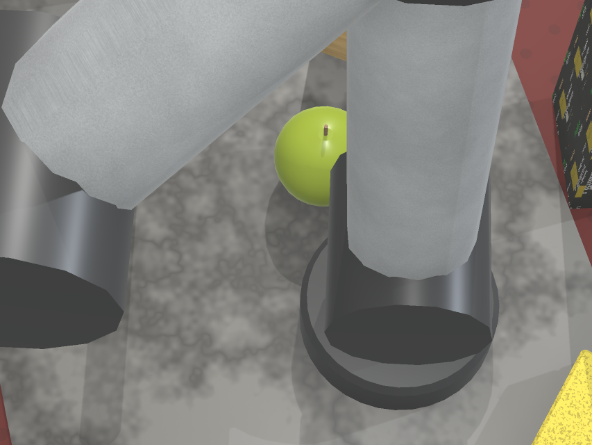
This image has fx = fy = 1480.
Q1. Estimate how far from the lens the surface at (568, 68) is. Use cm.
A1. 95.3 centimeters

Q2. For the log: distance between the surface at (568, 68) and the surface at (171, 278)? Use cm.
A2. 28.9 centimeters

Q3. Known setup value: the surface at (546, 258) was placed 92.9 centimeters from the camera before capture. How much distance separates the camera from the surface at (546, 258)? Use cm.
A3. 92.9 centimeters

